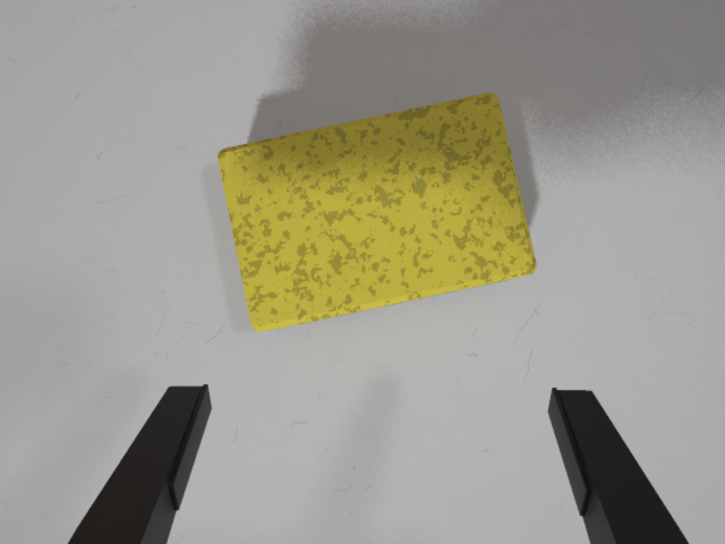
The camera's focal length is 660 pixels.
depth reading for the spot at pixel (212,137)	10.3 in
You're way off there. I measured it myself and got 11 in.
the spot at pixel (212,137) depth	11 in
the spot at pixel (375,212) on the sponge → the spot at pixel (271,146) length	1.8 in
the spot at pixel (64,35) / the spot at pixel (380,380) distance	7.9 in
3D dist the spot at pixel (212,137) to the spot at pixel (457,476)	6.9 in
